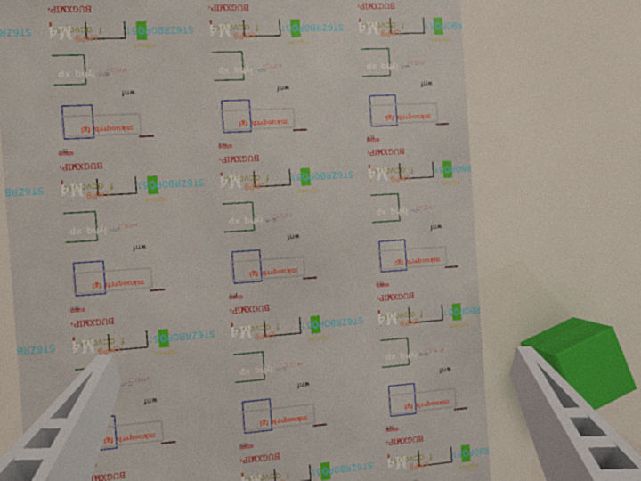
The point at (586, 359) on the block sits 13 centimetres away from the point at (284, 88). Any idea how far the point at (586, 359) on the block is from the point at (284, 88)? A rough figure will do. 13 centimetres
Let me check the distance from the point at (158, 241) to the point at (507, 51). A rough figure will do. 14 centimetres
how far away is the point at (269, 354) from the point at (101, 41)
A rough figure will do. 11 centimetres
